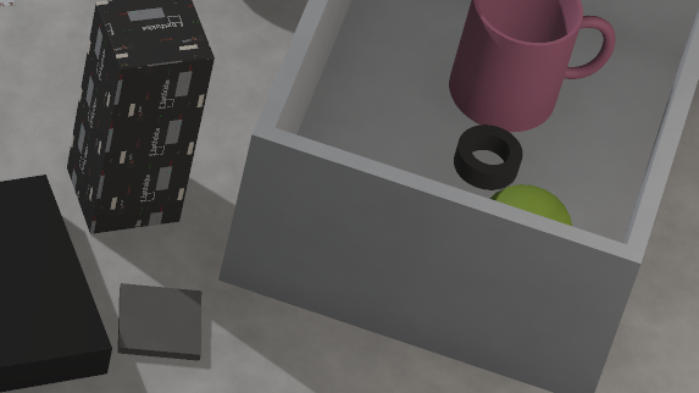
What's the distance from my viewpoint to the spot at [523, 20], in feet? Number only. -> 10.1
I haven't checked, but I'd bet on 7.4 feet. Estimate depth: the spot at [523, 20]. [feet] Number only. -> 10.1
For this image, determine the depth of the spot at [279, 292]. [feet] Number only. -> 9.5
